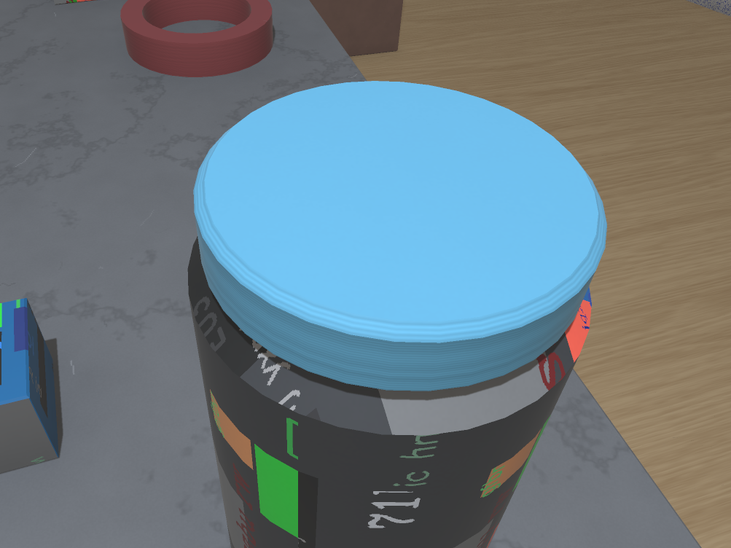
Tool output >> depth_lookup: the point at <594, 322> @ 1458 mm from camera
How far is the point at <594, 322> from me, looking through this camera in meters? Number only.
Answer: 1.458
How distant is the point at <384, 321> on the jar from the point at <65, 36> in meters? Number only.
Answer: 0.472
